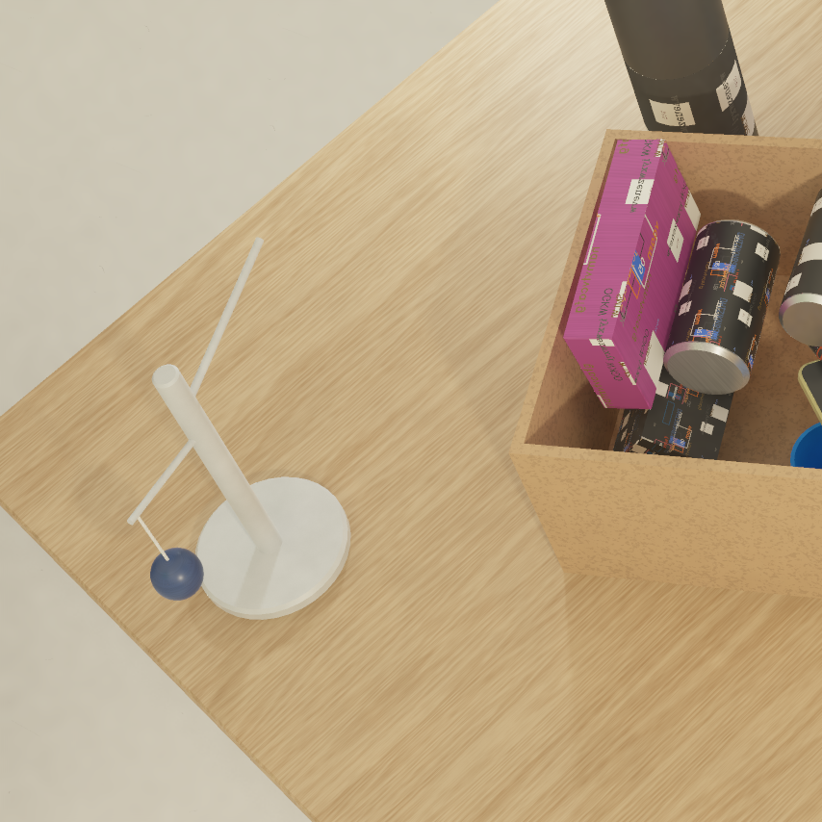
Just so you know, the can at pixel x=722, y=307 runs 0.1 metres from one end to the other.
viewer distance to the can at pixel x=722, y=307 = 1.49 metres.
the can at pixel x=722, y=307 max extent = 0.1 metres.
